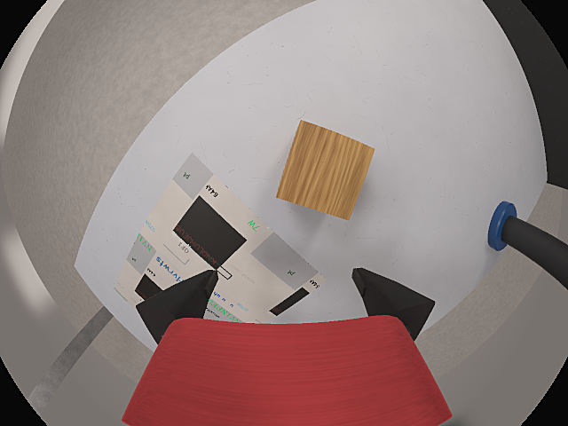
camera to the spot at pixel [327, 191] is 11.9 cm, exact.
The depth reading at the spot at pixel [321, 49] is 13.1 cm.
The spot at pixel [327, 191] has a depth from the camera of 11.9 cm.
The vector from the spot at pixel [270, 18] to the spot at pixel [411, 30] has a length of 93.3 cm.
